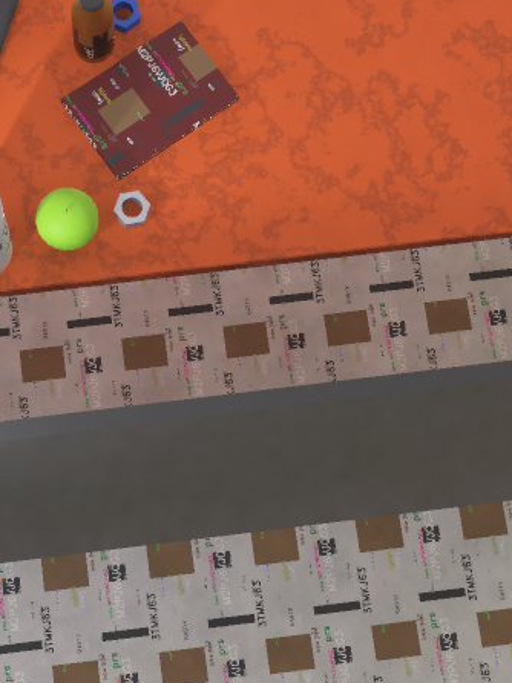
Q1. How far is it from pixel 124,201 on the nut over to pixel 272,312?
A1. 0.98 meters

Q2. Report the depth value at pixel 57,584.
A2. 2.98 meters

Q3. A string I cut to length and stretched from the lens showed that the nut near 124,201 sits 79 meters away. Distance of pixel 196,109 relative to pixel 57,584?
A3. 1.08 meters

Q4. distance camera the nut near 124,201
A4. That 79 meters doesn't fit this picture. I'd estimate 2.14 meters.

